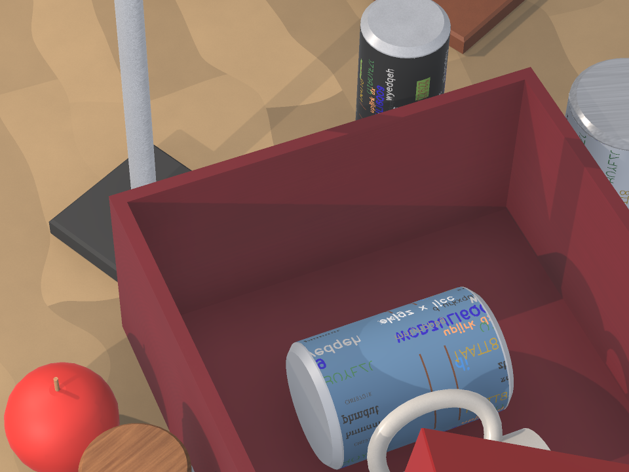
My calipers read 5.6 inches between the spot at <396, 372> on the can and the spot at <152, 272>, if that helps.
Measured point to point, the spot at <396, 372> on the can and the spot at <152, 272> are 5.6 inches apart.
